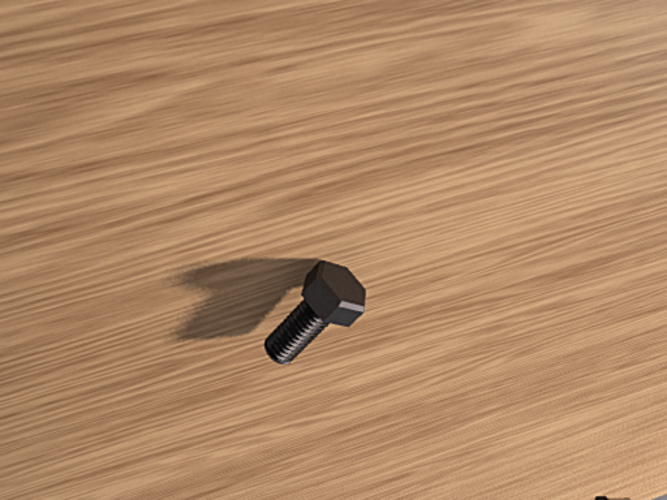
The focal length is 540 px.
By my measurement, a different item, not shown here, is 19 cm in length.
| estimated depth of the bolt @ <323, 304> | 13.6 cm. |
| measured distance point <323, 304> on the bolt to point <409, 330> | 6 cm. |
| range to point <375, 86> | 10.9 cm. |
